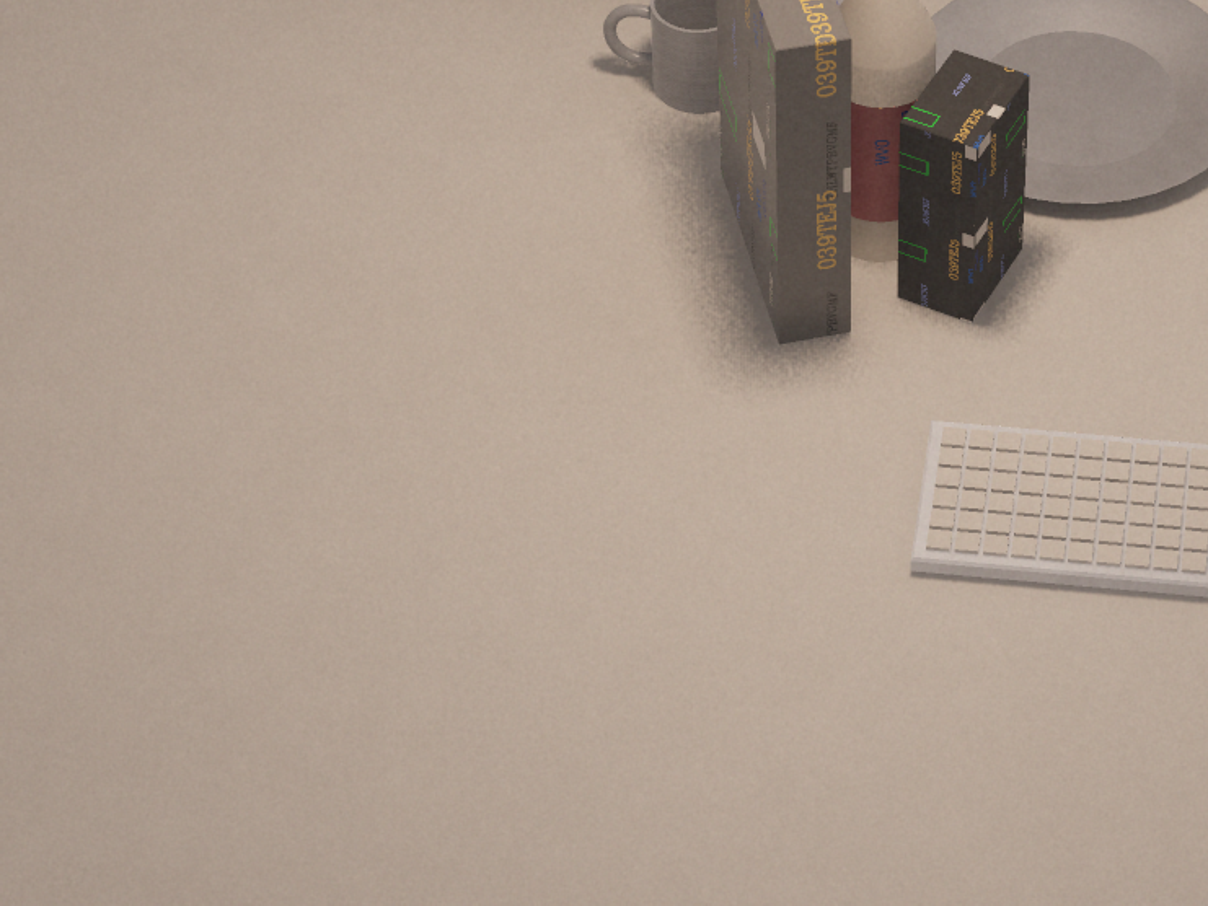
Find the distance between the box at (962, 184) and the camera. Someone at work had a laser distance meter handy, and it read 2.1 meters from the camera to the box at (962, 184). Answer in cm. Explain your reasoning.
Distance from the camera ≈ 210.0 cm (given)
Answer: 210.0 cm
